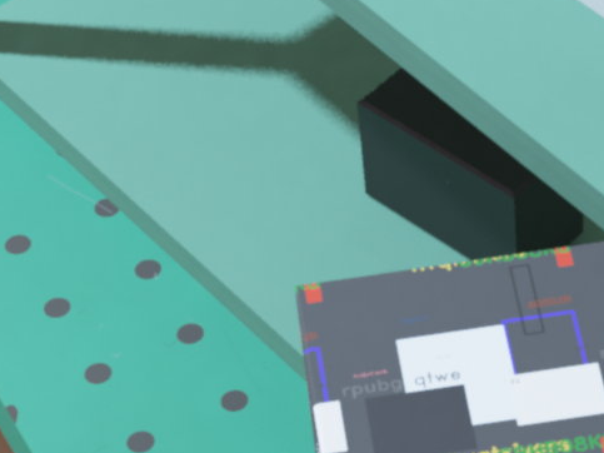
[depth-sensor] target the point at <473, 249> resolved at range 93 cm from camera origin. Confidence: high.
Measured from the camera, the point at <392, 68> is 99.9 cm away.
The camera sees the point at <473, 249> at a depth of 93 cm.
